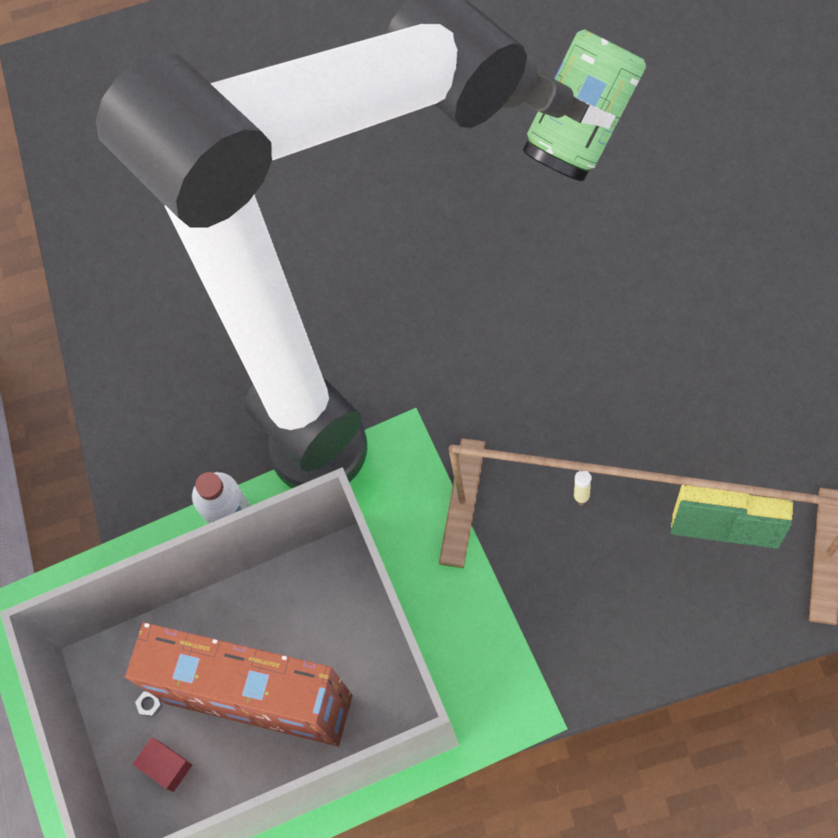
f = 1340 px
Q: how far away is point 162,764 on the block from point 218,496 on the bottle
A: Around 31 centimeters.
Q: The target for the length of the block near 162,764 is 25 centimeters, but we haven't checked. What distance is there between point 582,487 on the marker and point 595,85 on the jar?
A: Around 44 centimeters.
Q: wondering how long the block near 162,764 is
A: Around 5 centimeters.
